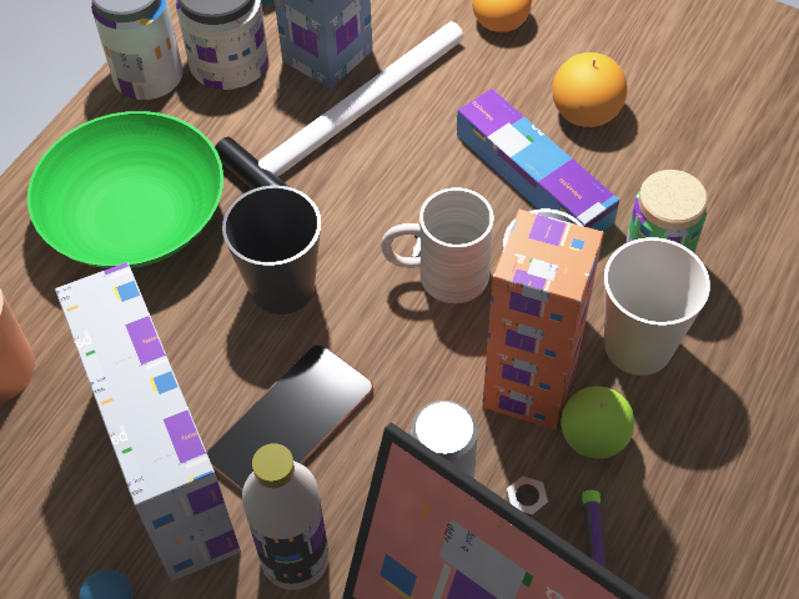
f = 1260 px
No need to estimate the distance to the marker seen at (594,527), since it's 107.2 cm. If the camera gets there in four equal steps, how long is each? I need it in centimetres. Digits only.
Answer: 26.8
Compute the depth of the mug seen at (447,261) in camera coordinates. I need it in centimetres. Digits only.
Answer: 115.6
